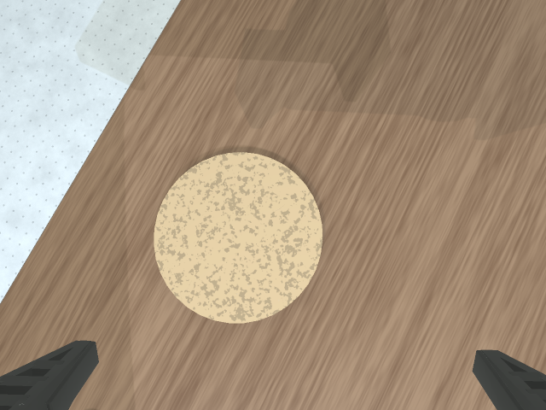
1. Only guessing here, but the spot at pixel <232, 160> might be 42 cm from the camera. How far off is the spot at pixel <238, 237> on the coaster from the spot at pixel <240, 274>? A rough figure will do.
approx. 2 cm
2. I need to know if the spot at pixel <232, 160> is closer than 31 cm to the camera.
yes
